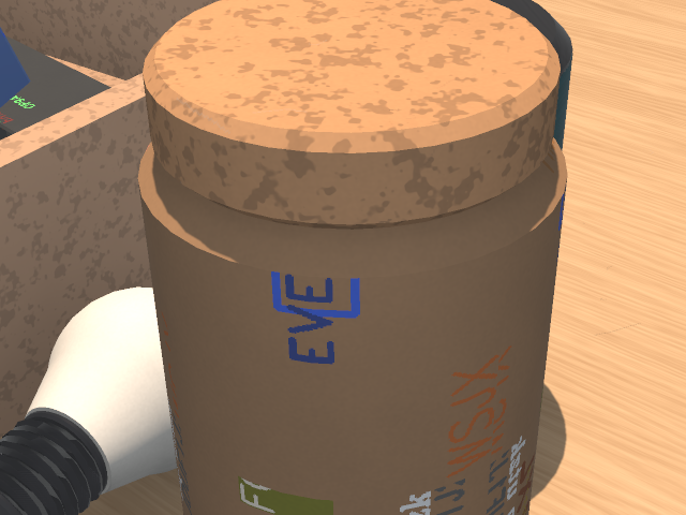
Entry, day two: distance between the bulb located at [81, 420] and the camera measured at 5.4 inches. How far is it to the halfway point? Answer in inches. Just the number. 2.7
